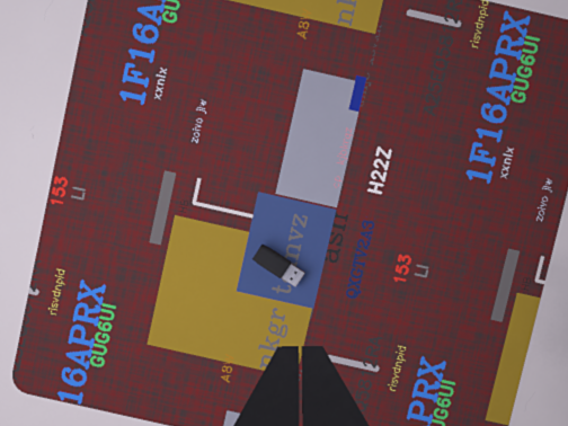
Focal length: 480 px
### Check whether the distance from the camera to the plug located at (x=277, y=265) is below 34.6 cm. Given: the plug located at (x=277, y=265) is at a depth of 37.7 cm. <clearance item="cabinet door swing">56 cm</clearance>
No

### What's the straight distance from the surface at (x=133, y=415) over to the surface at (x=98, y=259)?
About 13.1 cm

